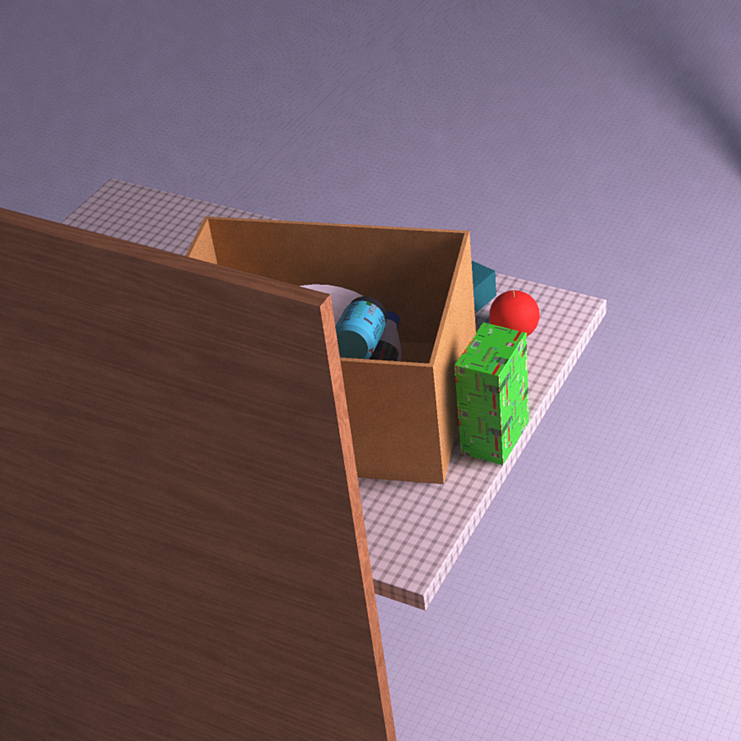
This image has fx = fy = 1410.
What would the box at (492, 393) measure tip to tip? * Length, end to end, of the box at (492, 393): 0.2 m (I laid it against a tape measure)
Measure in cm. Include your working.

Actual size = 20.0 cm (given)
There's nothing to calculate: the length is 20.0 cm.
